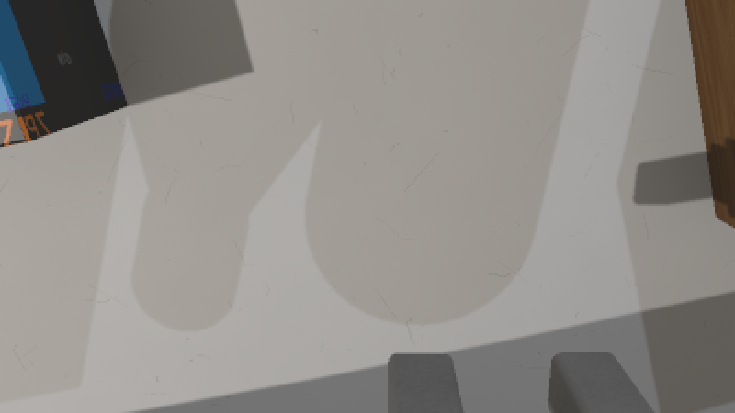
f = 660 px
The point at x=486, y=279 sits 9.6in from the camera.
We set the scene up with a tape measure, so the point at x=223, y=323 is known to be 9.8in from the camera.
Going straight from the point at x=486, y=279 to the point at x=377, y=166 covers 2.3in.
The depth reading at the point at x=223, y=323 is 9.8in.
